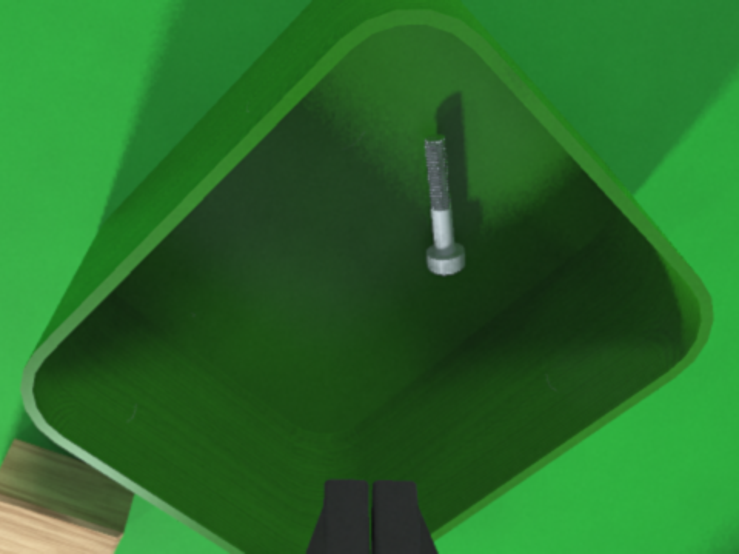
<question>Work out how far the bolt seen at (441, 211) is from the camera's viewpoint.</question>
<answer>23.3 centimetres</answer>
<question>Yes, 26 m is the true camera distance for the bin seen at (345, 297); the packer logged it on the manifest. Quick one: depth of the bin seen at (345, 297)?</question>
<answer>26 m can't be right. It looks like about 25.6 centimetres.</answer>
